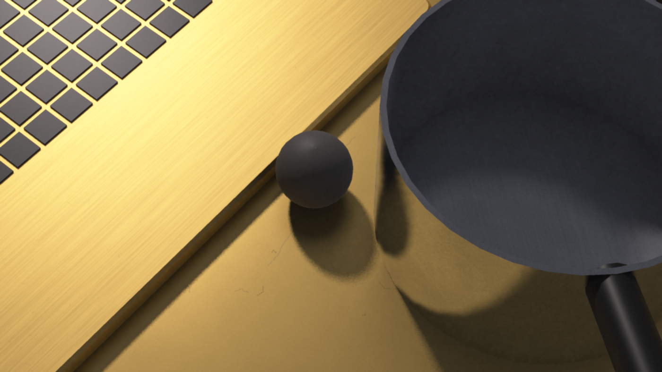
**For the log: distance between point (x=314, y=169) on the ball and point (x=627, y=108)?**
17.7 centimetres

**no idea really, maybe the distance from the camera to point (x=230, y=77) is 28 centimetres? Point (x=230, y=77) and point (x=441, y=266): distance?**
18.3 centimetres

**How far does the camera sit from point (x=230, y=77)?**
67.4 centimetres

